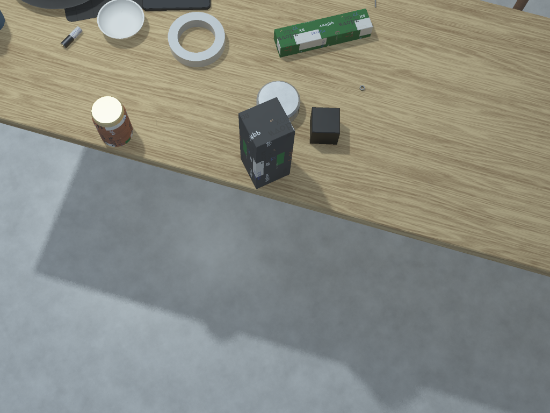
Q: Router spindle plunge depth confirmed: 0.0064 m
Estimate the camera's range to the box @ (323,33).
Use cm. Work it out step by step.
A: Physical size ≈ 5.5 cm
Edge pixels: (320, 19), (326, 46)
Size in the image = sqrt((326 - 320)^2 + (46 - 19)^2) = 28 px
Focal length ≈ 680 px
Distance from the camera = focal length * physical size / size in the image = 680 * 5.5 / 28 = 133.6 cm
